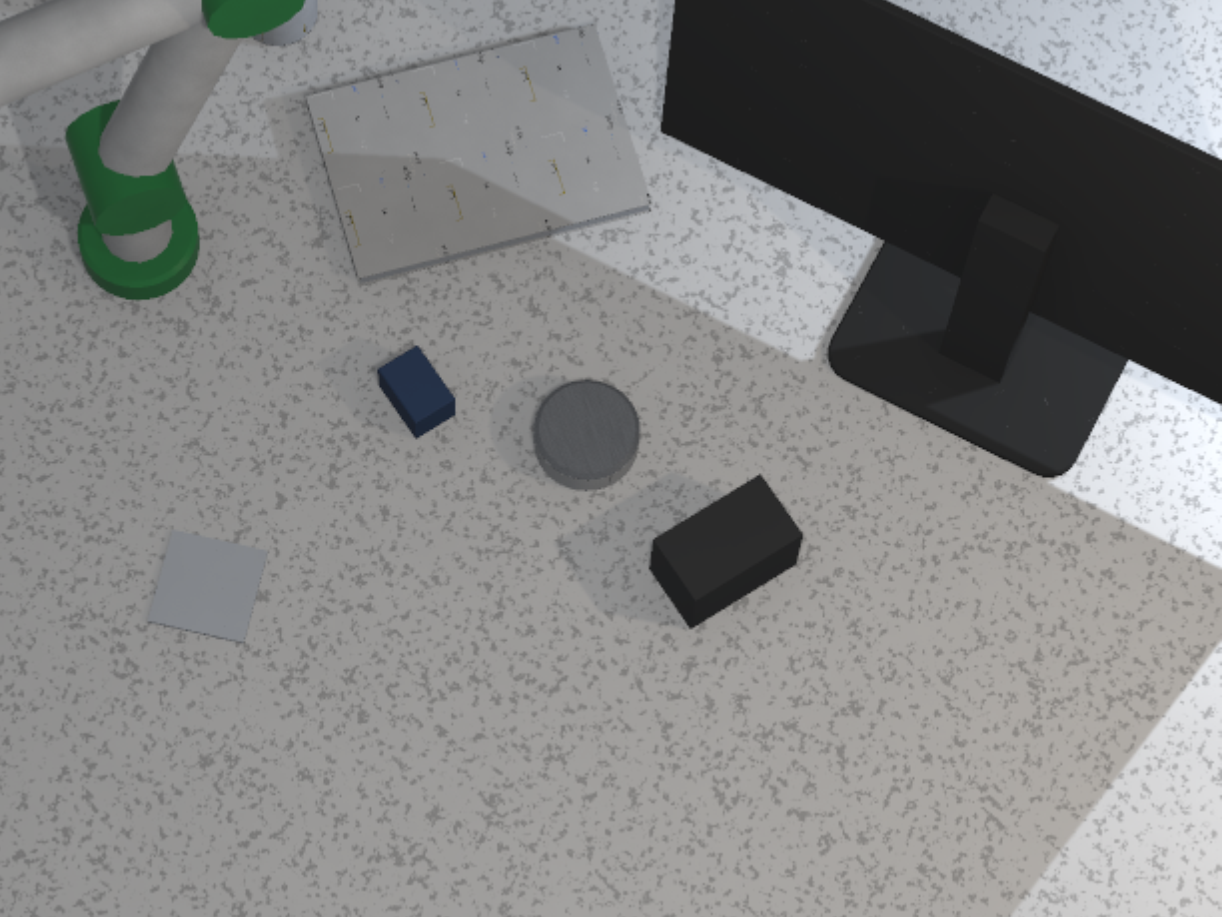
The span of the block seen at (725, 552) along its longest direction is 0.12m.
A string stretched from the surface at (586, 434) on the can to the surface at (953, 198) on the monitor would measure 0.36m.
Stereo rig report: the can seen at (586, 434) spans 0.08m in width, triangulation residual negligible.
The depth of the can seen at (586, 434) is 3.06m.
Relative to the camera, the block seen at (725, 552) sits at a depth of 2.99m.
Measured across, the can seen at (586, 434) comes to 0.08m.
